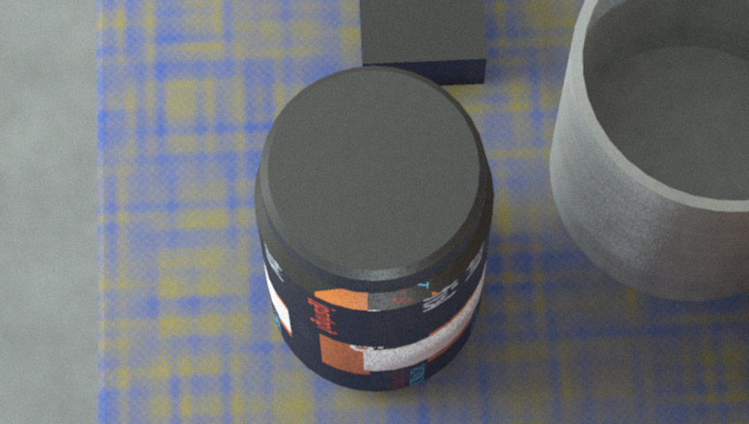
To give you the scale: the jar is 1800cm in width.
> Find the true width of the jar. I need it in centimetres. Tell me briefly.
About 5.9cm, going by the photo. Is 1800cm a typo?
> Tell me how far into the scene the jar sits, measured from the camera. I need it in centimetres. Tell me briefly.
It's 55cm away.
